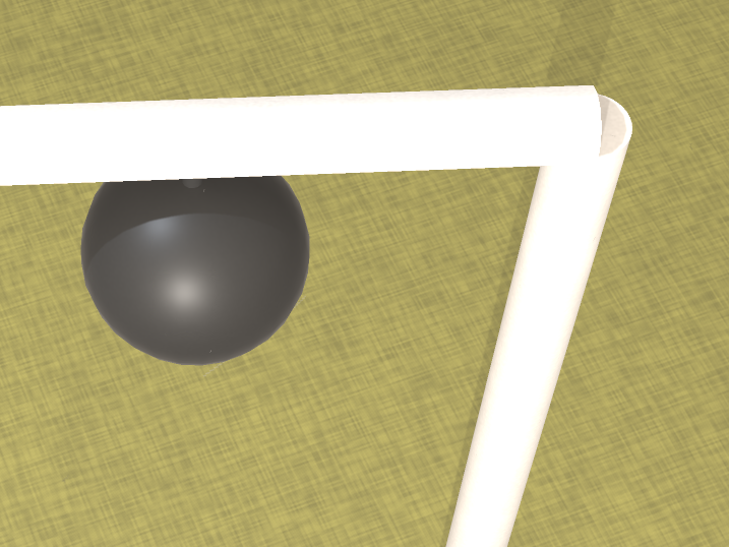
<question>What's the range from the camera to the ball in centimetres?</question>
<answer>37.8 cm.</answer>
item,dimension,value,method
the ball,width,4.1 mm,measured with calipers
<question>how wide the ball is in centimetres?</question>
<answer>That 4.1 mm doesn't fit this picture. I'd estimate 4.1 cm.</answer>
